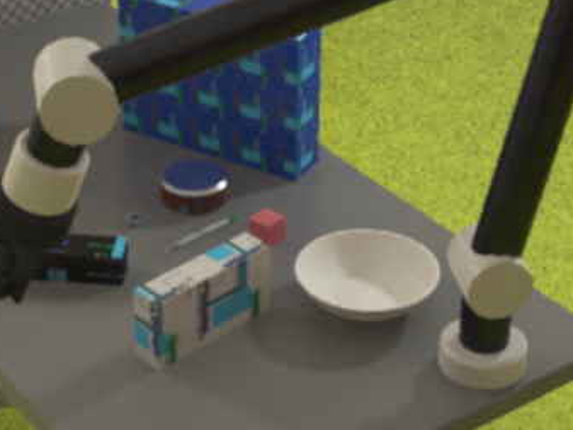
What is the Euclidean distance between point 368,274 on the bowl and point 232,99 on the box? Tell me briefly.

They're about 0.32 m apart.

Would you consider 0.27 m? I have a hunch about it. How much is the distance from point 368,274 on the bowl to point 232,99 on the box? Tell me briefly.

My estimate is 0.32 m.

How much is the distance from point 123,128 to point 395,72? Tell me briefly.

It comes to 1.72 m.

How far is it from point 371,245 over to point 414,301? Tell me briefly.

0.14 m or so.

